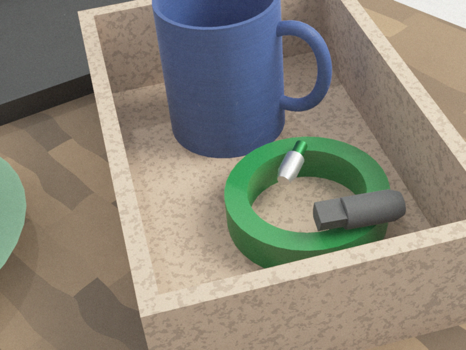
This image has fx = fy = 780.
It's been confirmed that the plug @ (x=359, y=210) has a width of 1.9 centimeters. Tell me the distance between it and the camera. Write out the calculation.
Real size = 1.9 cm, as given
Edges: (356, 194), (362, 226)
Size in the image = √((362 - 356)² + (226 - 194)²) = 33 px
Depth = focal length · real size / size in the image = 780 · 1.9 / 33 = 44.9 cm
